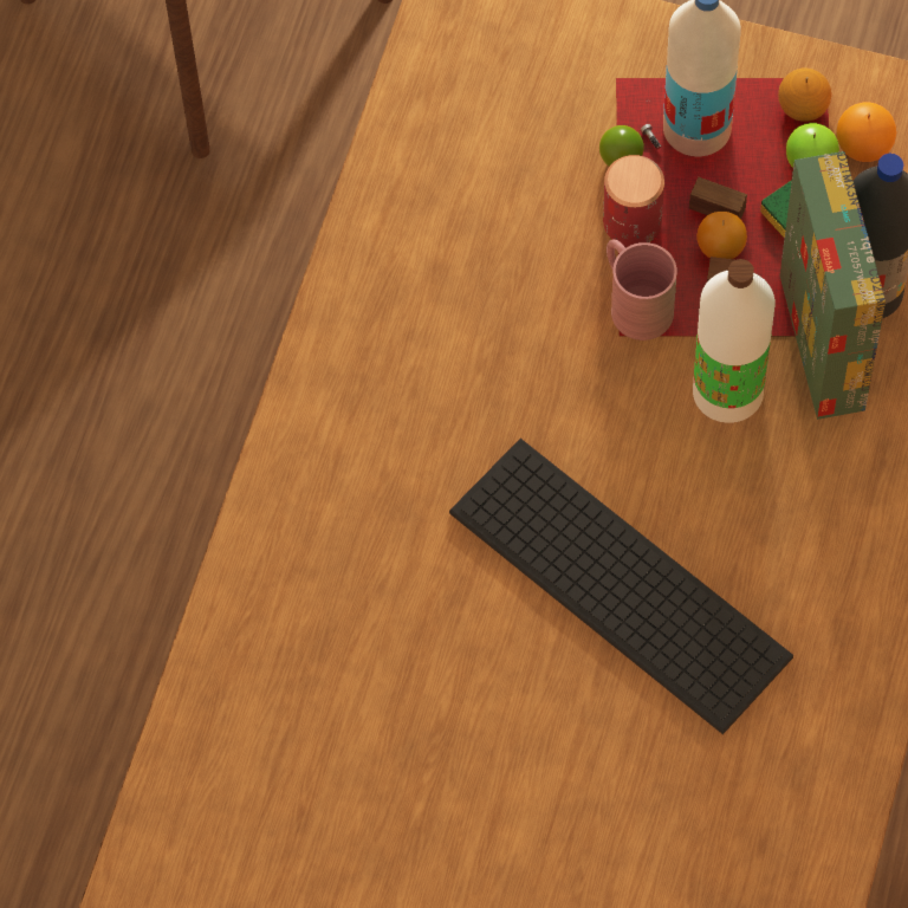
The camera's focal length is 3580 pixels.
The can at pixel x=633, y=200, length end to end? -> 12 cm
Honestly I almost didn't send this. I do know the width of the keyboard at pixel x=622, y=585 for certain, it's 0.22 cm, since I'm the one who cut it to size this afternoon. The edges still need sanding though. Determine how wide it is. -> 0.22 cm can't be right. It looks like about 13 cm.
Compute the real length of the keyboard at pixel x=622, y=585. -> 43 cm
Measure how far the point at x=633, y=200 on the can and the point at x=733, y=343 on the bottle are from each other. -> 29 cm
